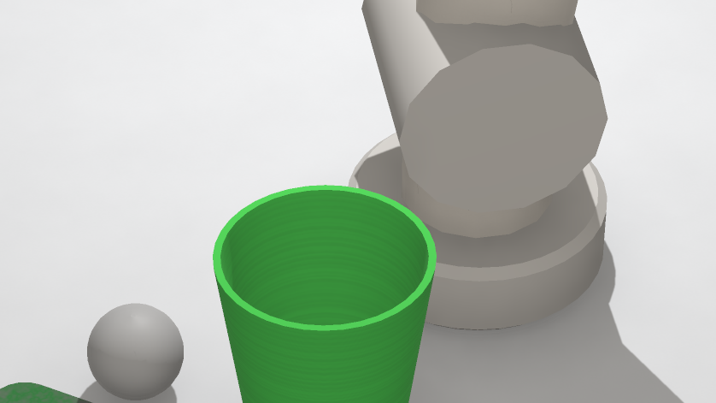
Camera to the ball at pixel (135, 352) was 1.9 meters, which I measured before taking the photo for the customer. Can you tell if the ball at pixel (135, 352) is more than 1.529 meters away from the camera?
Yep.
